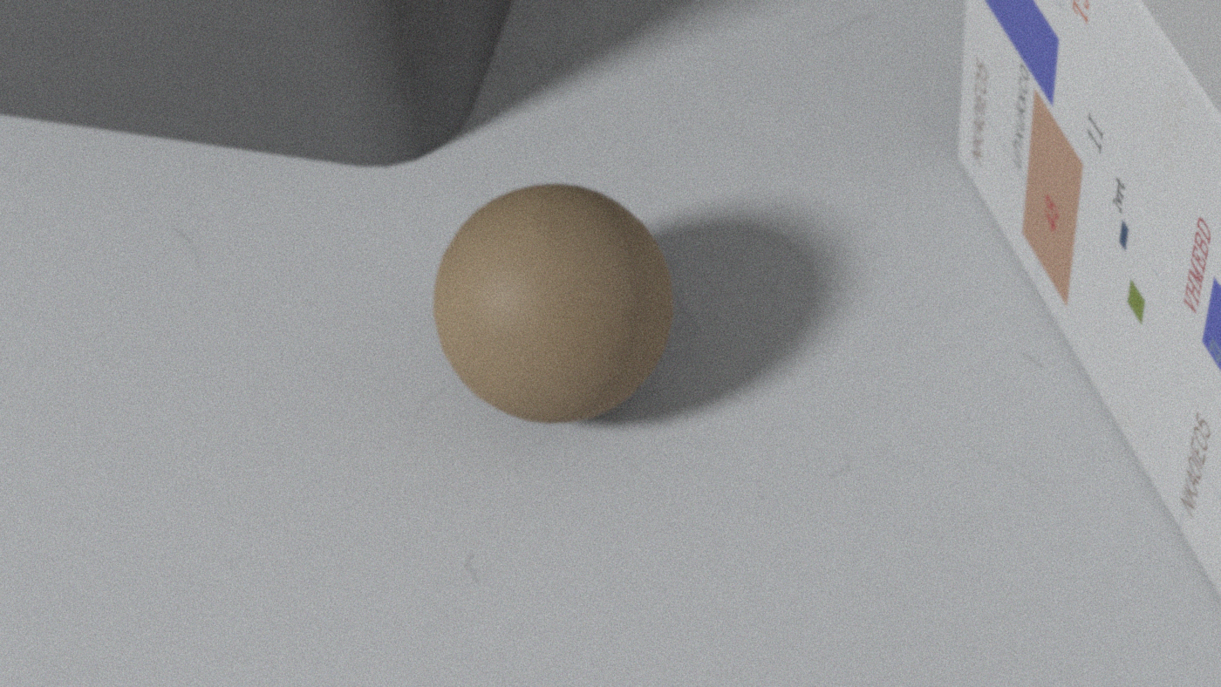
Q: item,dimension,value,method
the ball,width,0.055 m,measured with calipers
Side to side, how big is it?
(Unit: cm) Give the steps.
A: Real span = 5.5 cm, as given
So the width is 5.5 cm.
